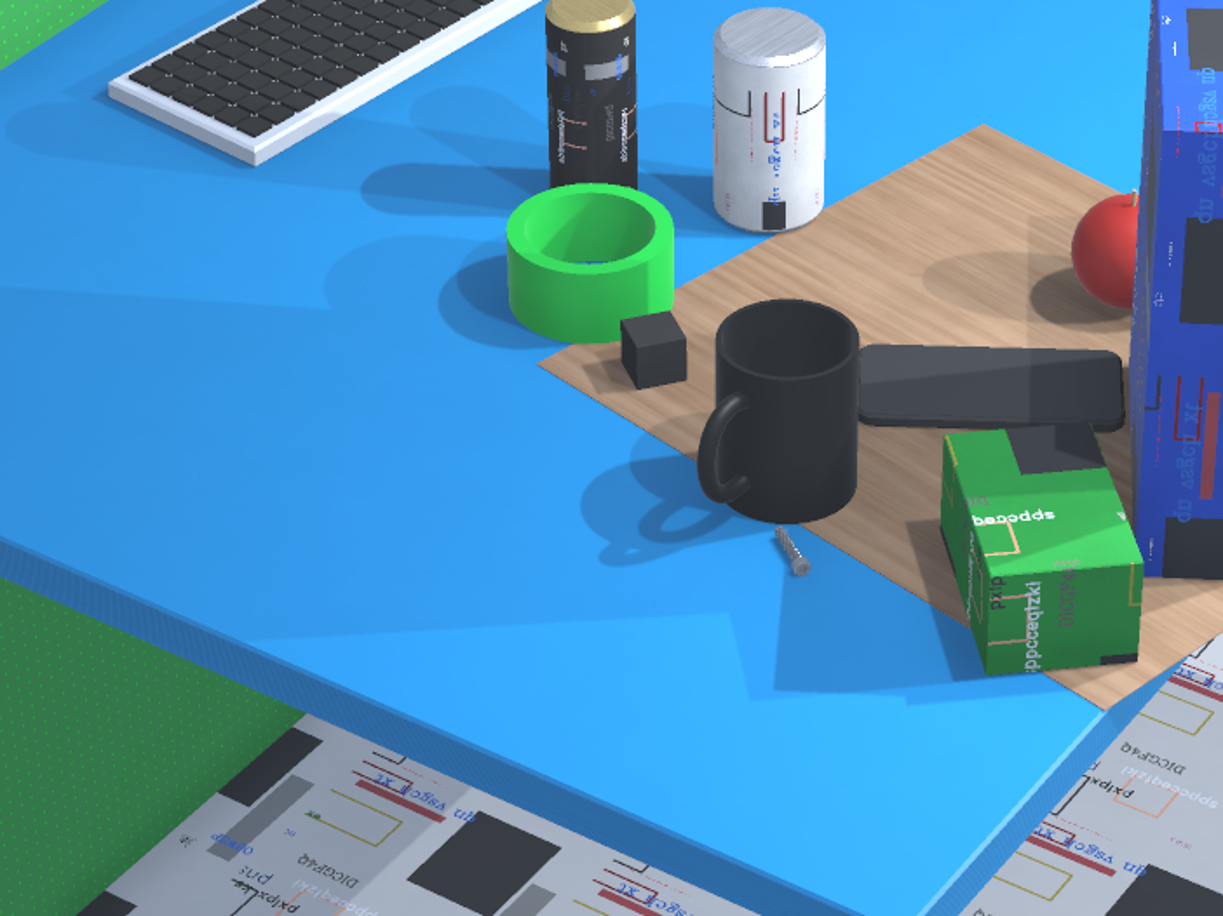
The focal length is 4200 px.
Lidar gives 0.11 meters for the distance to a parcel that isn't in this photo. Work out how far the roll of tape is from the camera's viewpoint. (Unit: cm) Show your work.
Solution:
True span ≈ 9.5 cm
Edges: (507, 263), (673, 263)
Span in the image = 673 - 507 = 166 px
Depth = focal length × true span / span in the image = 4200 × 9.5 / 166 = 240.4 cm
